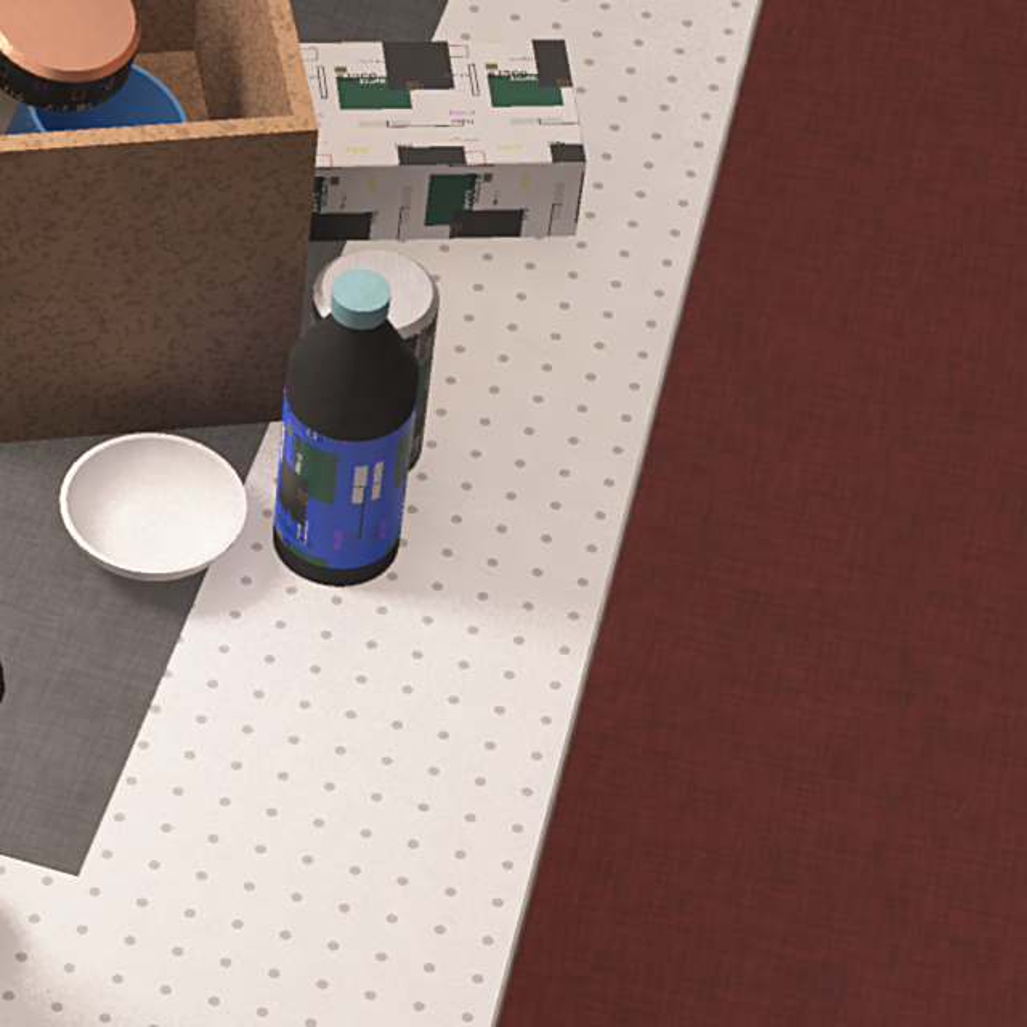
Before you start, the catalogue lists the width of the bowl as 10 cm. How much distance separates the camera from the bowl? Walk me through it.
Real size ≈ 10.0 cm (from the question)
Endpoints: (61, 507), (246, 507)
Size in the image = 246 - 61 = 185 px
Focal length ≈ 5230 px
Distance from the camera = focal length · real size / size in the image = 5230 · 10.0 / 185 = 282.7 cm
